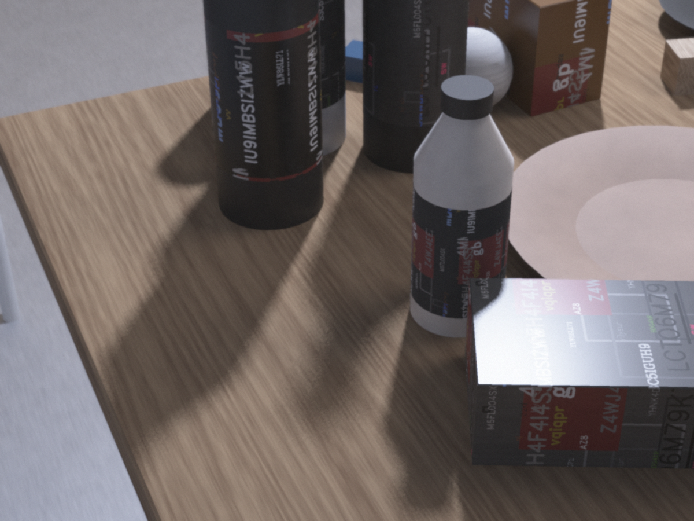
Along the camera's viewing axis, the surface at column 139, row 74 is 285.1 centimetres out.
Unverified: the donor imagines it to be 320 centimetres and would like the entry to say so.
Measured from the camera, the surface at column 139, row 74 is 285.1 centimetres away.
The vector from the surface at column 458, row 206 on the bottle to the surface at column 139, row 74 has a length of 220.6 centimetres.
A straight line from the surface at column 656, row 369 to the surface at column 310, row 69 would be 30.9 centimetres long.
